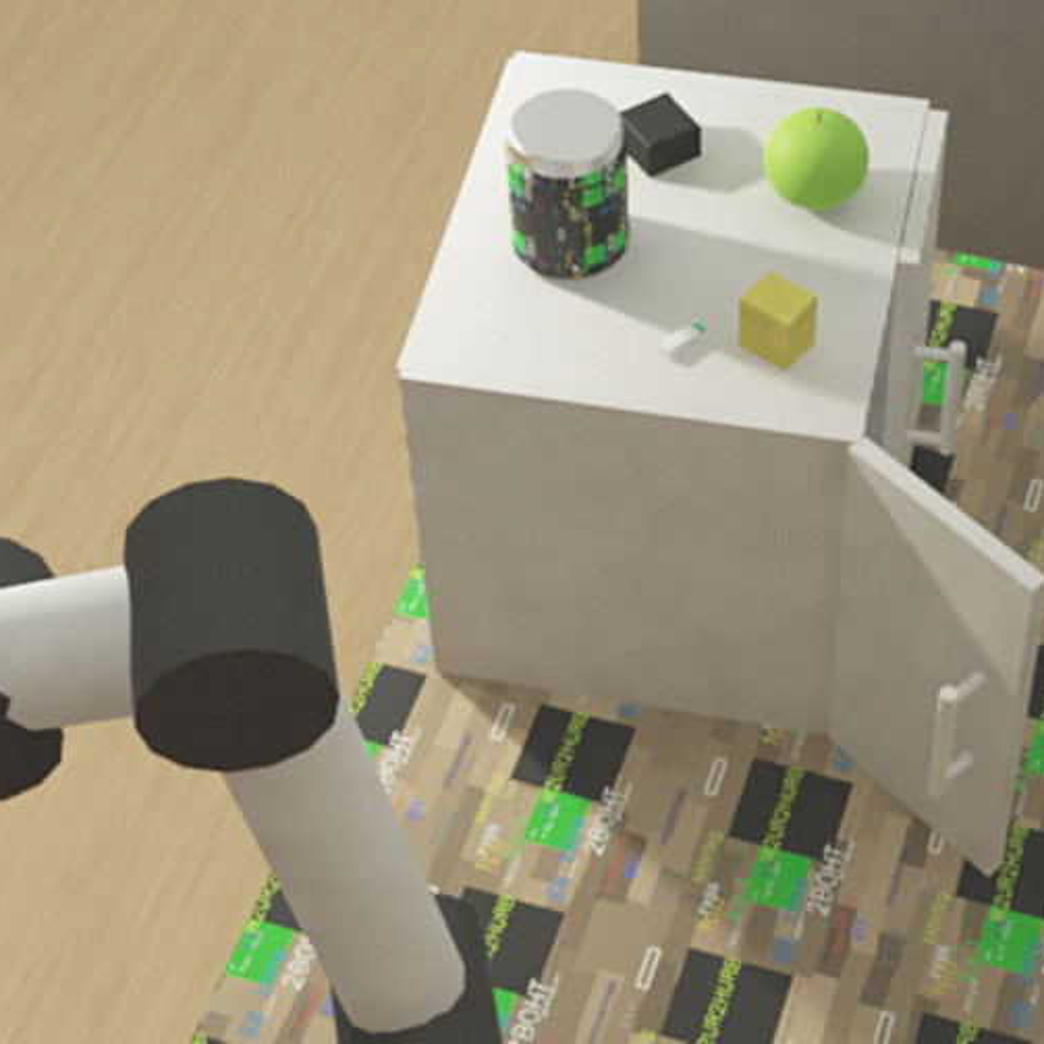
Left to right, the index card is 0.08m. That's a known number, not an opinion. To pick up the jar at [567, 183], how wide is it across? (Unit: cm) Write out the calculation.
Distance from the camera ≈ 168.1 cm
Opposite edges: (508, 185), (628, 182)
Apparent size = √((628 - 508)² + (185 - 182)²) = 120 px
Focal length ≈ 2600 px
Physical size = distance from the camera · apparent size / focal length = 168.1 · 120 / 2600 = 7.8 cm
